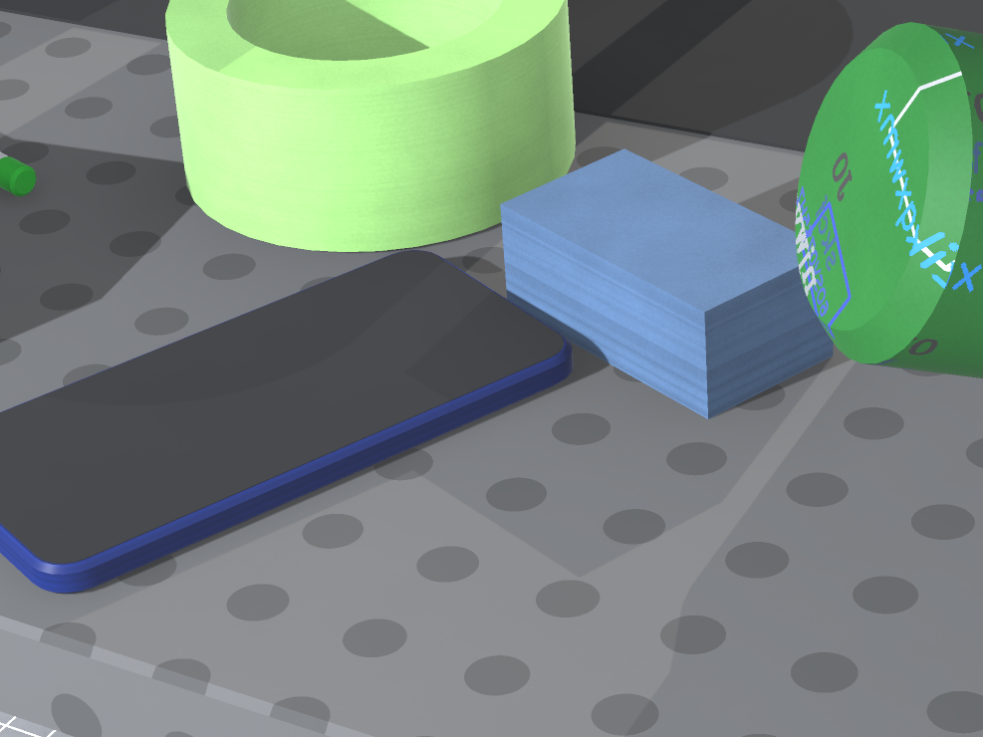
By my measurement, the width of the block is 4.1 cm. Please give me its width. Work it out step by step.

Real span = 4.1 cm (from the question)
So the width is 4.1 cm.
